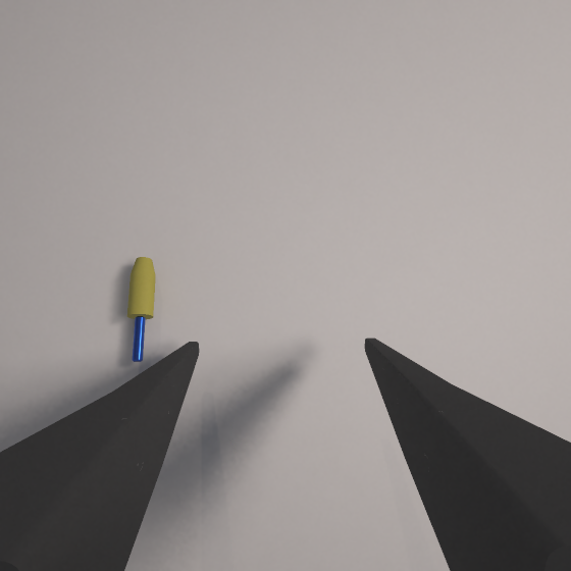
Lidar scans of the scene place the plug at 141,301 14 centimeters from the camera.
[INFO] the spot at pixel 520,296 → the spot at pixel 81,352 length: 19.2 centimeters
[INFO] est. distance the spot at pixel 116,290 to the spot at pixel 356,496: 11.8 centimeters
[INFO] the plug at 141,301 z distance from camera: 14 centimeters
